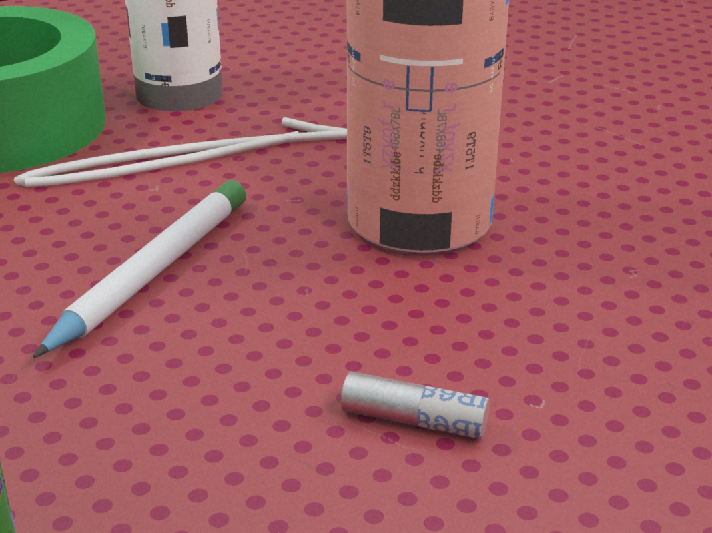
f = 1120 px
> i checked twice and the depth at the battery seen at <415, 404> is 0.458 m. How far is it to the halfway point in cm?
22.9cm
